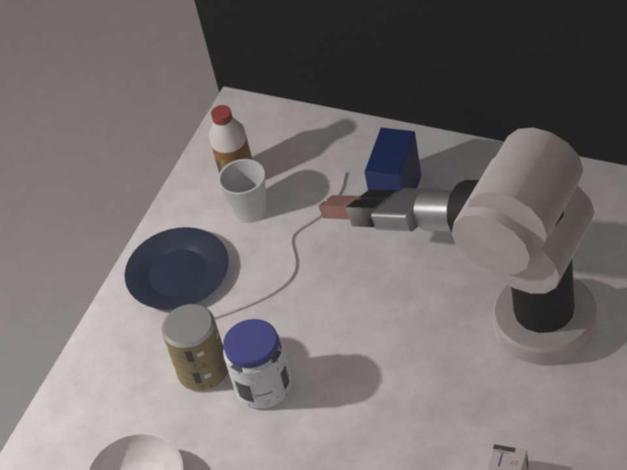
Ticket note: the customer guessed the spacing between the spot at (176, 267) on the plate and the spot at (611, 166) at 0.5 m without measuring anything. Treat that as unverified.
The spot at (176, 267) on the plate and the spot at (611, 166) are 0.7 m apart.
